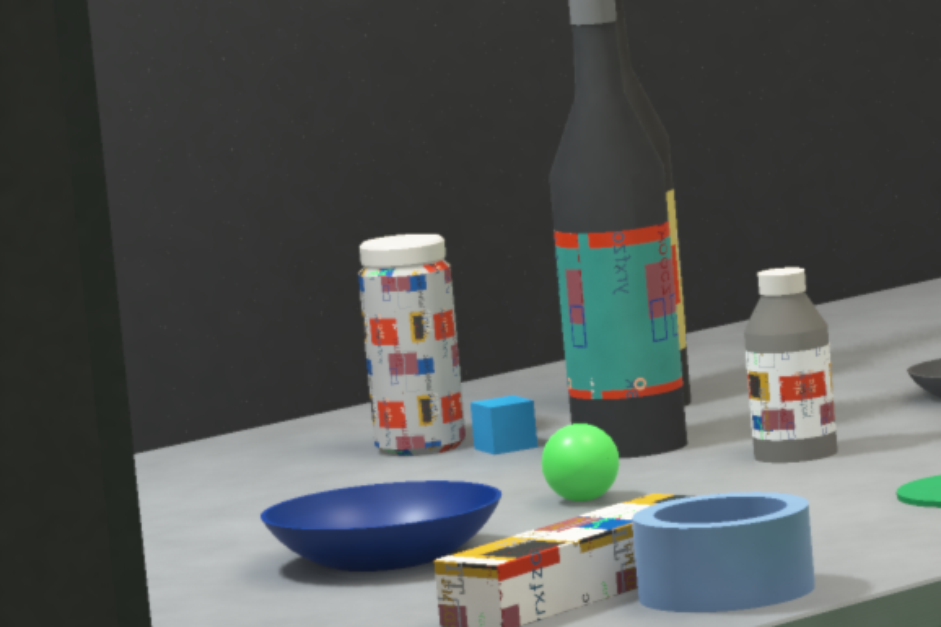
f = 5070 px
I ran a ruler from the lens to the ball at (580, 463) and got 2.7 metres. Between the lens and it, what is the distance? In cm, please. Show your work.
Depth ~ 270.0 cm (given)
Answer: 270.0 cm
